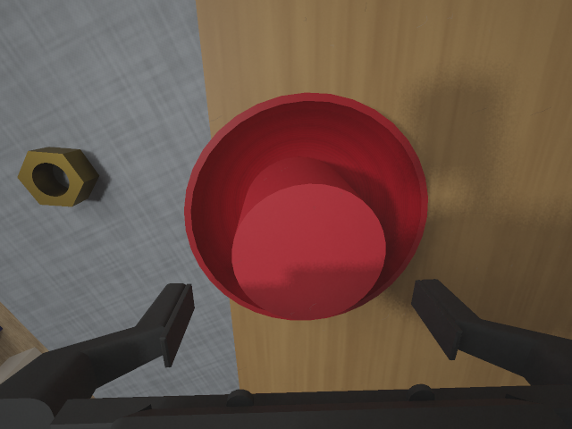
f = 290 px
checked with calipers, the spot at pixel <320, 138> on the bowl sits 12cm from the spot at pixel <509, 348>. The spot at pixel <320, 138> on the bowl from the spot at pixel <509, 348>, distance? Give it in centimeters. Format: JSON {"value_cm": 12}
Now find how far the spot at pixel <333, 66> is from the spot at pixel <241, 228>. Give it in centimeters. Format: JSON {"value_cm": 10.3}
